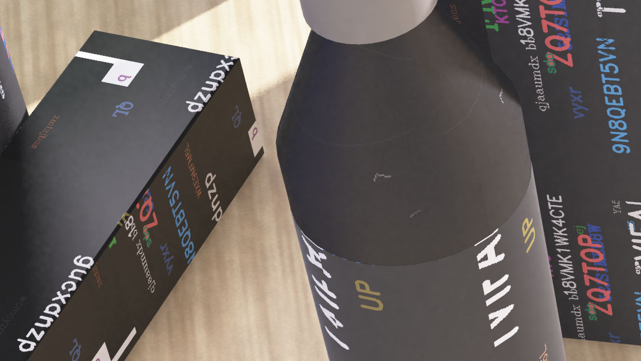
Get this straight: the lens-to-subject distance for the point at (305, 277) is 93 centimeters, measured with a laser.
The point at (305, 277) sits 93 centimeters from the camera.
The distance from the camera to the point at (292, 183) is 76.2 centimeters.
